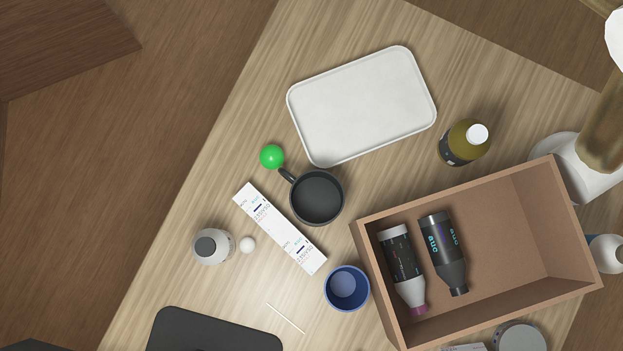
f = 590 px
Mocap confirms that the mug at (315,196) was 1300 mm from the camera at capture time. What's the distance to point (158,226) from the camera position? Point (158,226) sits 2151 mm from the camera.
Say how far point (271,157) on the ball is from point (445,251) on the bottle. The 3D distance between point (271,157) on the ball and point (445,251) on the bottle comes to 415 mm.
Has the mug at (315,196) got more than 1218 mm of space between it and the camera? yep
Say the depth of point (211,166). Relative to the camera, point (211,166) sits at a depth of 1312 mm.
